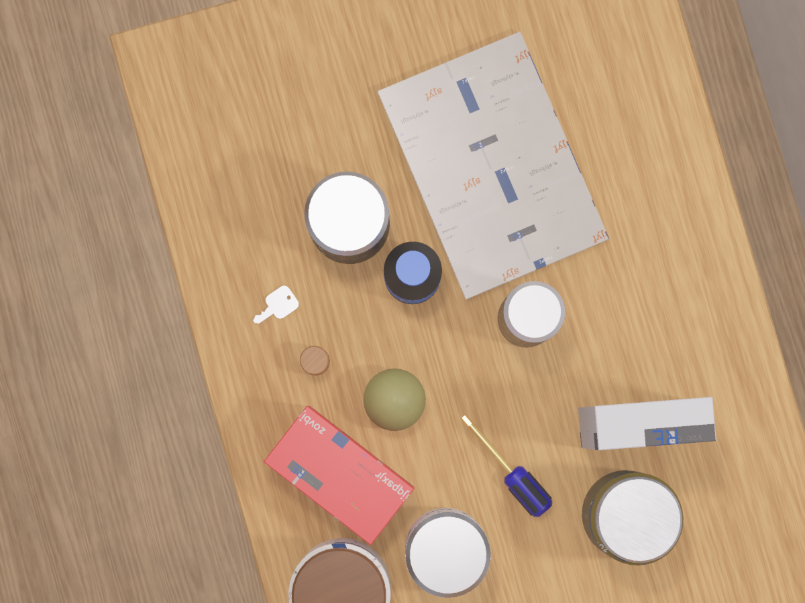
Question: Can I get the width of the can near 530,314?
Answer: 0.05 metres

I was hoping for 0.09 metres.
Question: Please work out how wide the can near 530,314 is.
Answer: 0.05 metres

